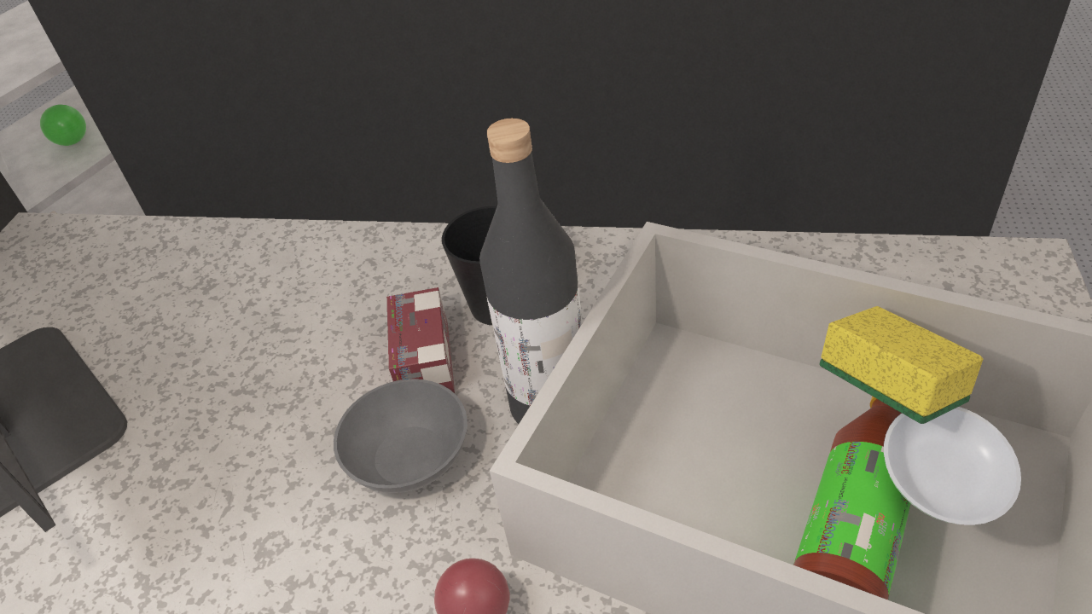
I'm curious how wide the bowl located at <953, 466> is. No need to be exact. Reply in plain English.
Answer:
9 centimeters or so.
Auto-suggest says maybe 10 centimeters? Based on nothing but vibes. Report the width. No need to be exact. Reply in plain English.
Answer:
That'd be about 9 centimeters.
